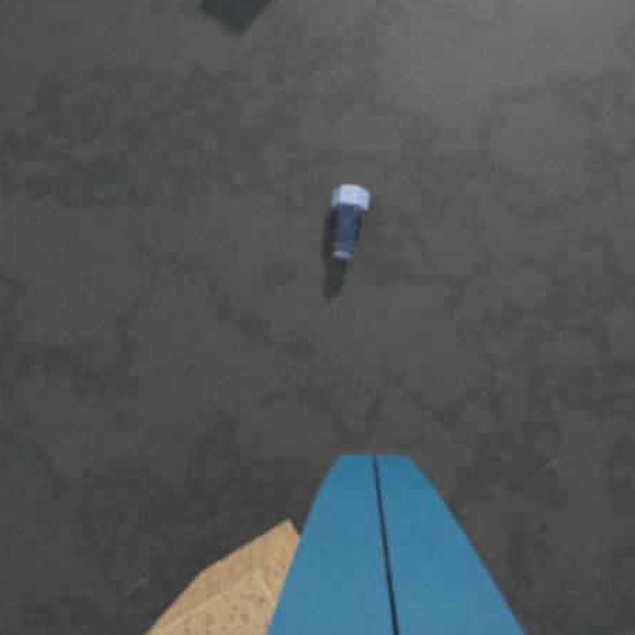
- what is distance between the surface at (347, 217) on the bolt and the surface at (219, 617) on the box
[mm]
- Around 214 millimeters, point to point.
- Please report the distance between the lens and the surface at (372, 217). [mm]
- Roughly 317 millimeters from the viewpoint.
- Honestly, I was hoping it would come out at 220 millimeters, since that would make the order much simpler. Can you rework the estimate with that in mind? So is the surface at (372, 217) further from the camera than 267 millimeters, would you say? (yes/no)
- yes
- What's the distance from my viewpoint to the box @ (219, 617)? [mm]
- I'd say 218 millimeters.
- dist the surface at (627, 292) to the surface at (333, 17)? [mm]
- It's about 249 millimeters.
